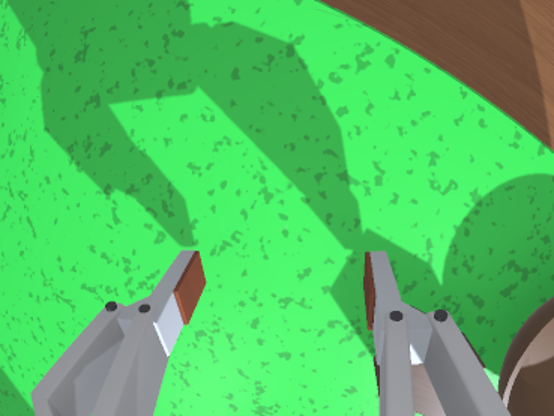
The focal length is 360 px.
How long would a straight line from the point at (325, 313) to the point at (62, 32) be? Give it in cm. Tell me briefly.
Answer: About 21.9 cm, straight-line.
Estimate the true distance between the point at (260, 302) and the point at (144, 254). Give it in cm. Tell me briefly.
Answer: They're about 6.6 cm apart.
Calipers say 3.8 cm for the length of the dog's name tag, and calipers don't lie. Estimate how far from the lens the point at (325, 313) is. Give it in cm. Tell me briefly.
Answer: Roughly 17.2 cm from the viewpoint.
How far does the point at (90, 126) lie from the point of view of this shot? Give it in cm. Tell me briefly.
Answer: The depth is 17.9 cm.
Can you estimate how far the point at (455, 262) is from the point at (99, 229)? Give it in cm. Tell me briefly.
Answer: That's roughly 18.7 cm.
